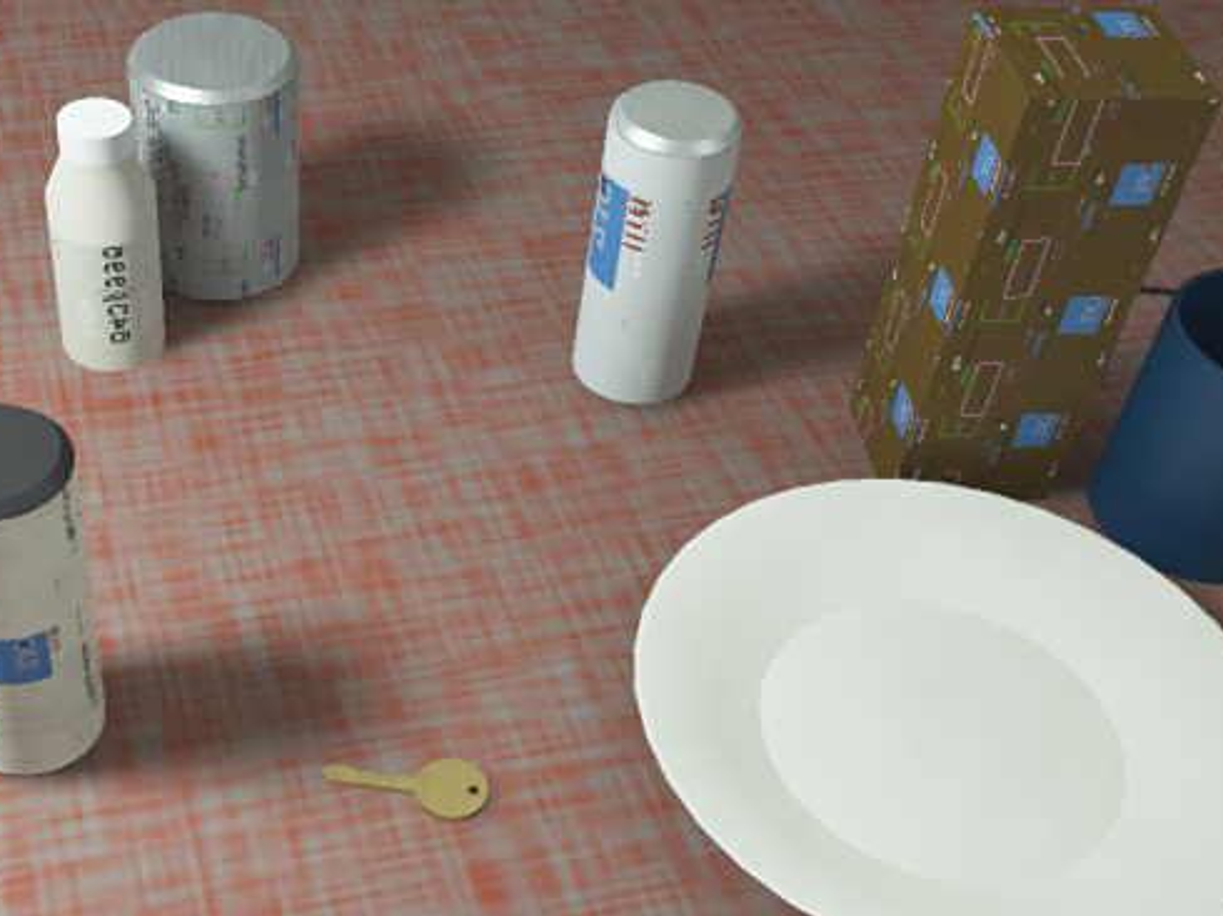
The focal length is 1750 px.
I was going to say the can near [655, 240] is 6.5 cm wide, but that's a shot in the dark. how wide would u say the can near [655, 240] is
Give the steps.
Depth ≈ 71.7 cm
Edges: (591, 230), (714, 255)
Size in the image = sqrt((714 - 591)^2 + (255 - 230)^2) = 126 px
True size = depth * size in the image / focal length = 71.7 * 126 / 1750 = 5.2 cm
